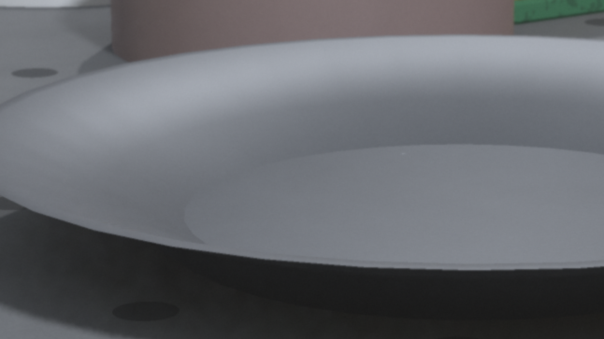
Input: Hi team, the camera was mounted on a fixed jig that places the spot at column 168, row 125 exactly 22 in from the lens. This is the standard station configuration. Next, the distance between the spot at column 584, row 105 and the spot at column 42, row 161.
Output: 5.3 in
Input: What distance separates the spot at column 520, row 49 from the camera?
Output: 23.8 in
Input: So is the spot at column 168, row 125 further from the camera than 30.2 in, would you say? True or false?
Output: False
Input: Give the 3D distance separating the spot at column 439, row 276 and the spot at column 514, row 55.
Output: 6.9 in
